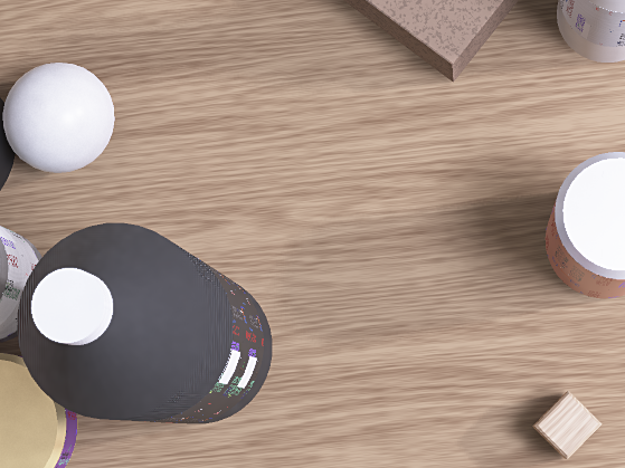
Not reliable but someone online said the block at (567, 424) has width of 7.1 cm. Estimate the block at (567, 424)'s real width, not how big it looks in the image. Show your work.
Depth ≈ 85.5 cm
Opposite edges: (549, 442), (584, 407)
Size in the image = √((584 - 549)² + (442 - 407)²) = 49 px
Focal length ≈ 1550 px
True size = depth × size in the image / focal length = 85.5 × 49 / 1550 = 2.7 cm
